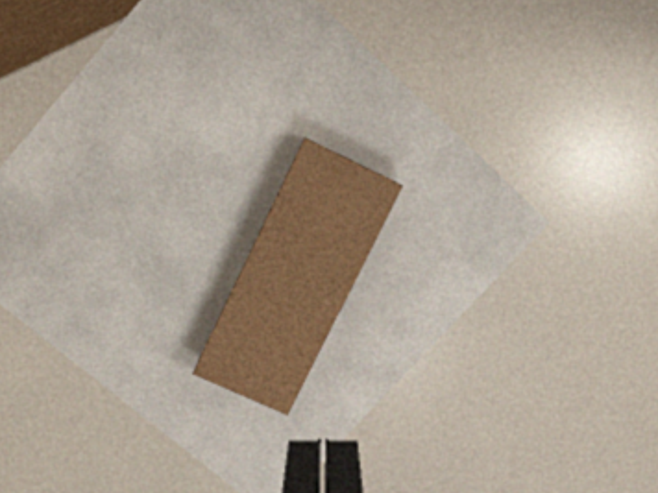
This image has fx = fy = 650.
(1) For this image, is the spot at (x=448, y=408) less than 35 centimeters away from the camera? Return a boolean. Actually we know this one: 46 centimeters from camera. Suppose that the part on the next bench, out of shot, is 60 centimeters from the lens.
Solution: False
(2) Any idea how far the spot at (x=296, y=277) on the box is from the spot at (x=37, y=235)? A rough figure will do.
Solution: 17 centimeters
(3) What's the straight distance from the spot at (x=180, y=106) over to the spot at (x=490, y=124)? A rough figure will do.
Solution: 20 centimeters
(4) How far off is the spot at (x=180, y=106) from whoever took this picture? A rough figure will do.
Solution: 41 centimeters
